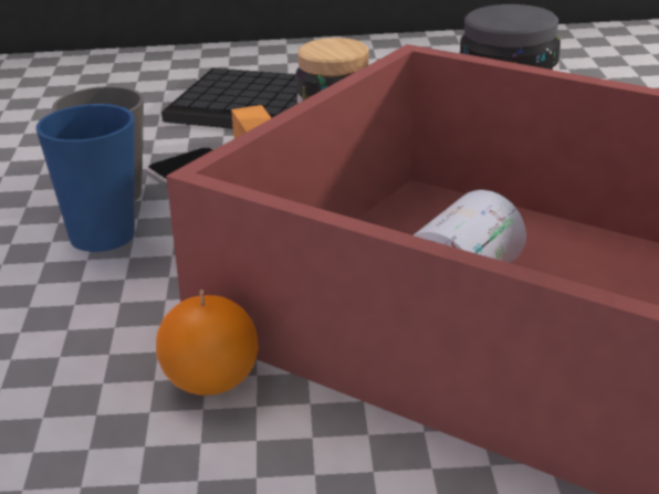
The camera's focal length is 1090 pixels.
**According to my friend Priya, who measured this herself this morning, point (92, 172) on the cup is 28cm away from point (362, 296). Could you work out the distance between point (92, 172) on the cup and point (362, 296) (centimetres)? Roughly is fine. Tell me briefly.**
From what you told me, 28cm.

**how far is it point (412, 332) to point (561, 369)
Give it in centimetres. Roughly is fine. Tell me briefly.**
It comes to 9cm.

